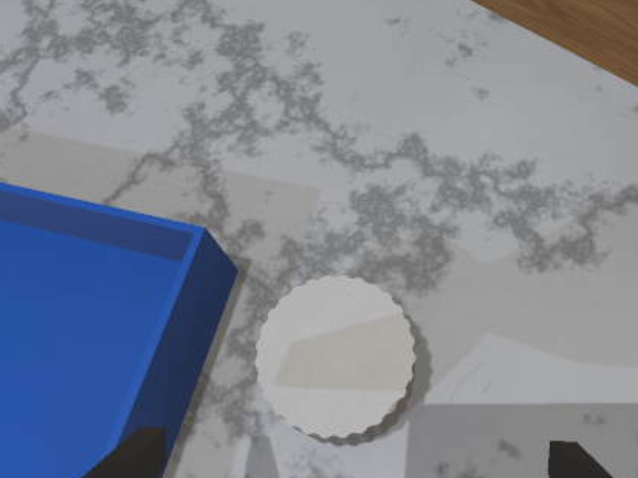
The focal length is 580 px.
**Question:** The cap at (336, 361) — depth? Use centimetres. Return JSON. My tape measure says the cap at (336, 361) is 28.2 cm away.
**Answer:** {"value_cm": 28.2}

